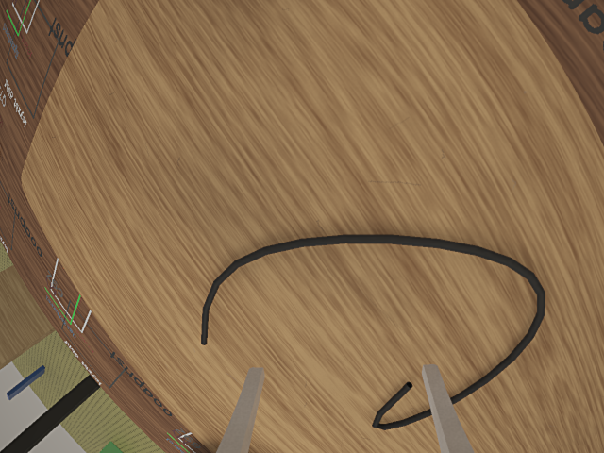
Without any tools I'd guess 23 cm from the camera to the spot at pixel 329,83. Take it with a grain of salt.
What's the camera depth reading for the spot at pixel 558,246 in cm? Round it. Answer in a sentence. The distance from the camera to the spot at pixel 558,246 is 11 cm.
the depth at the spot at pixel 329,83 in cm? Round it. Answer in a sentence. The spot at pixel 329,83 sits 13 cm from the camera.
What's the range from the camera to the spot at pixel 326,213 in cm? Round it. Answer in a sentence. Seen from the camera, the spot at pixel 326,213 lies at a depth of 15 cm.
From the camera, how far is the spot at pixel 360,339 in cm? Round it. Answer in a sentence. The depth at the spot at pixel 360,339 is 16 cm.
